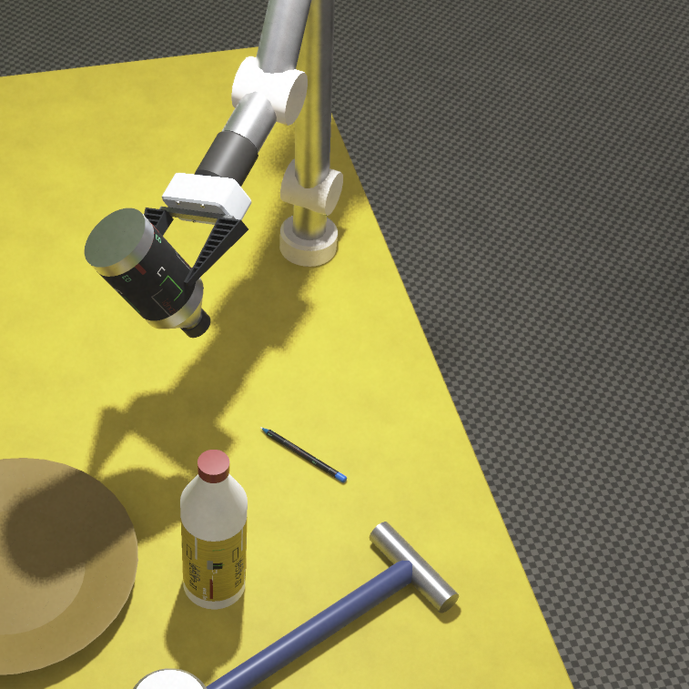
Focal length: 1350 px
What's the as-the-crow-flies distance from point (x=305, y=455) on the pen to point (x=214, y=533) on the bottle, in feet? About 0.8 feet, straight-line.
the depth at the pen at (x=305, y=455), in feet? About 4.9 feet.
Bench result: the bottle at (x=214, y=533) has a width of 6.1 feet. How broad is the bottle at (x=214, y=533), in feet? It looks closer to 0.2 feet, so I'd double-check that 6.1 feet.
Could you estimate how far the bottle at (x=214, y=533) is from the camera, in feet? Its depth is about 4.2 feet.
